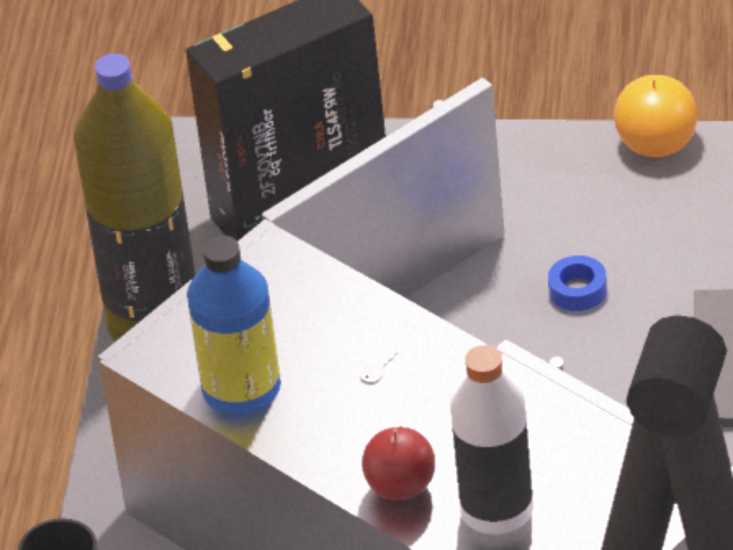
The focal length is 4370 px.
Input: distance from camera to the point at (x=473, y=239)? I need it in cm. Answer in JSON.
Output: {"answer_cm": 403}
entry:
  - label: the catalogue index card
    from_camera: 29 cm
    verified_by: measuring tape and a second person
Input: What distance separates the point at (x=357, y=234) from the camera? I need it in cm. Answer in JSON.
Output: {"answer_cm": 391}
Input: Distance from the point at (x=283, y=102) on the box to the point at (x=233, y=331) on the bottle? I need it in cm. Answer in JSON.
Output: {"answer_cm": 45}
